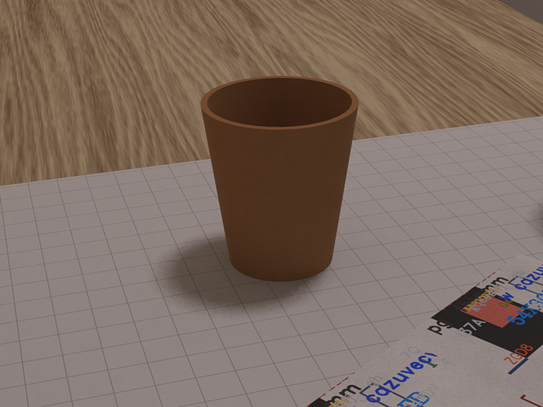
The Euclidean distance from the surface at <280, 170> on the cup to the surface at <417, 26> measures 47cm.
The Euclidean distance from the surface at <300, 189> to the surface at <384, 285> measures 6cm.
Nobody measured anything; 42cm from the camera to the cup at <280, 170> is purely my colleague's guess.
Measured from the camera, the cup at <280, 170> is 43cm away.
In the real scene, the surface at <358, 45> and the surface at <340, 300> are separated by 41cm, point to point.
